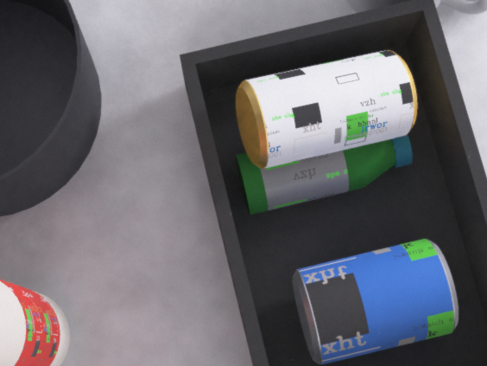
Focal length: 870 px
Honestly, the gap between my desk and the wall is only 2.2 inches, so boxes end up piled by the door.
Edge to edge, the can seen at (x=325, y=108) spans 2.5 inches.
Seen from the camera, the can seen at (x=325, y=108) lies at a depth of 24.4 inches.
